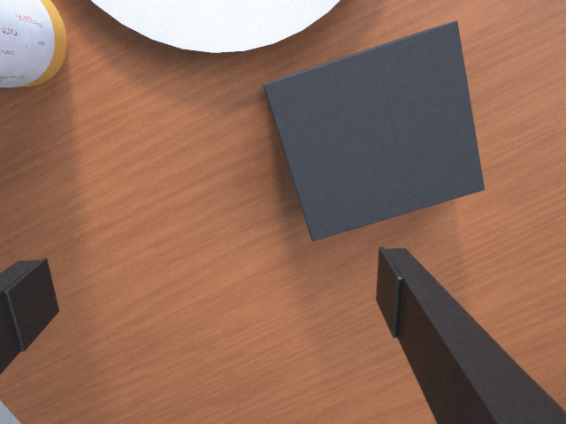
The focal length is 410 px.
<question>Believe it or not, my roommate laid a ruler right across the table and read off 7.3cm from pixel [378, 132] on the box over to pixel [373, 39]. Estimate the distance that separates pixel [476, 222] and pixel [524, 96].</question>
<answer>around 9.2cm</answer>
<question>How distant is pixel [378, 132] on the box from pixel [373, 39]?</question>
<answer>7.3cm</answer>
